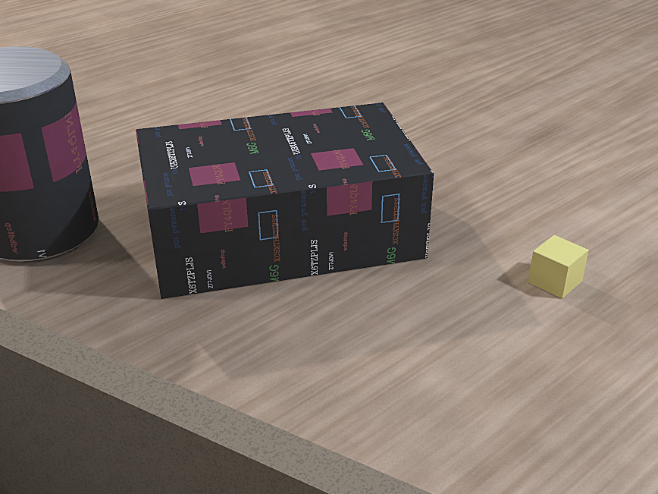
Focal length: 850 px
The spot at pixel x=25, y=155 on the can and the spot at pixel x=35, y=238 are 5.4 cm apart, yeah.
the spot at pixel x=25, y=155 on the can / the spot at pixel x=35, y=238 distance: 5.4 cm.
